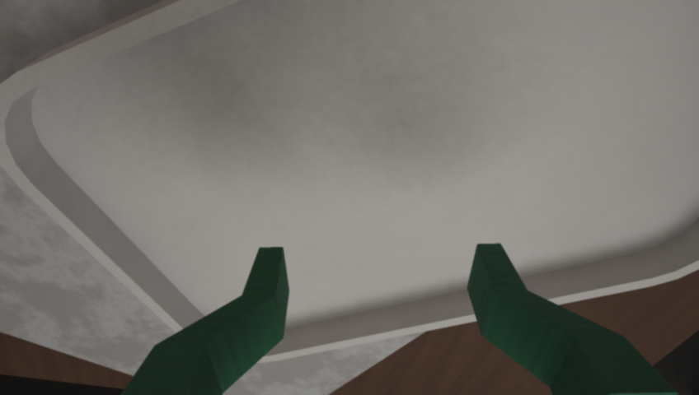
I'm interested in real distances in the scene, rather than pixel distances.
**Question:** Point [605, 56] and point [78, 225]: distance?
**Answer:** They're about 0.209 m apart.

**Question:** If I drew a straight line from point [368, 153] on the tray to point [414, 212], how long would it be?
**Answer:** Straight line: 0.037 m.

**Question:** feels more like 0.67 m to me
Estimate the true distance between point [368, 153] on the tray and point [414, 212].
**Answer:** Roughly 0.037 m in a straight line.

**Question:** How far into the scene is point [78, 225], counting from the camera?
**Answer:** Estimated at 0.176 m.

